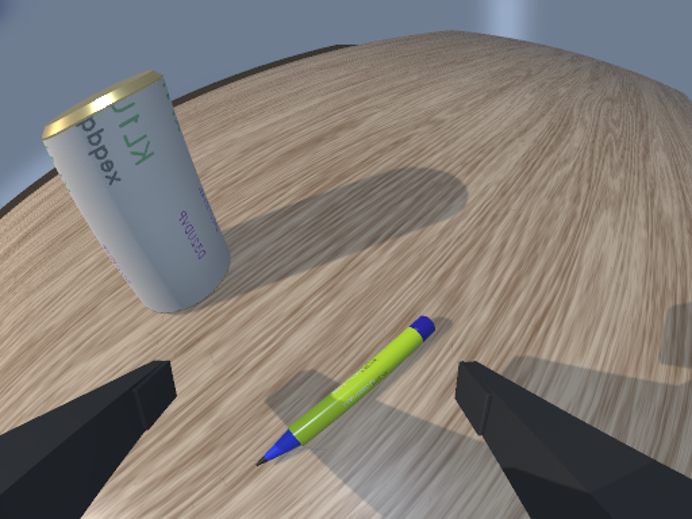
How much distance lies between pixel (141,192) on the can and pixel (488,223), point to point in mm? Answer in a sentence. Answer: I get 196 millimeters.
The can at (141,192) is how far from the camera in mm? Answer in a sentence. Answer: I'd estimate 122 millimeters.
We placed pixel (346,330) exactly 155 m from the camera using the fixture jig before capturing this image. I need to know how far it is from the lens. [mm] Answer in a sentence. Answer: It looks closer to 155 millimeters, so I'd double-check that 155 m.
